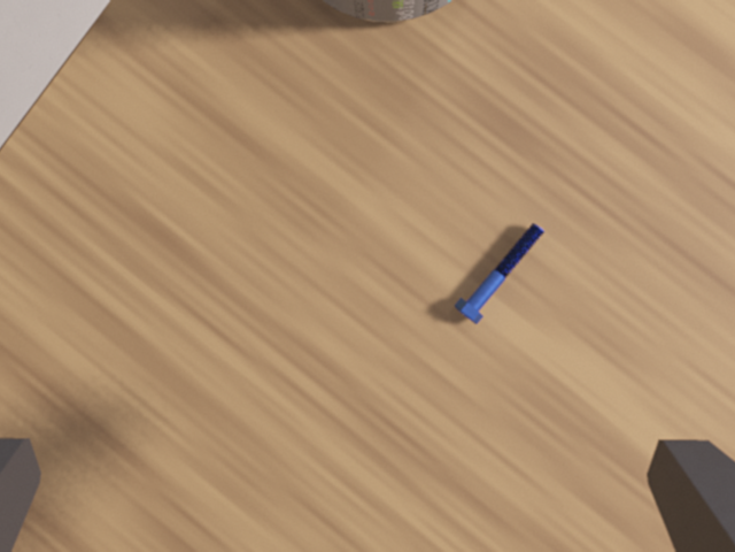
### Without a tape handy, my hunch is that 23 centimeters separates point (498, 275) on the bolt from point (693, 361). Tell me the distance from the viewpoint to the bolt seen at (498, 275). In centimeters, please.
19.9

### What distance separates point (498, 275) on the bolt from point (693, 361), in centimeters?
6.5

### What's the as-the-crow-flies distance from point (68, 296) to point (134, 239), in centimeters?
2.8

